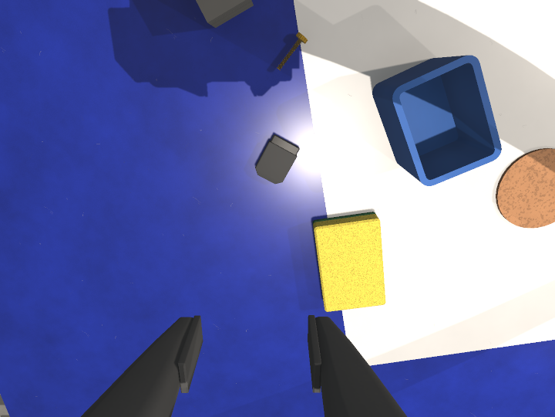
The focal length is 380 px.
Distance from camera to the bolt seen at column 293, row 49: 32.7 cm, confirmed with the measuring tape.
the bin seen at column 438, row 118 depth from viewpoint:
35 cm.
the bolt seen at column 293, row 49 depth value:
32.7 cm.
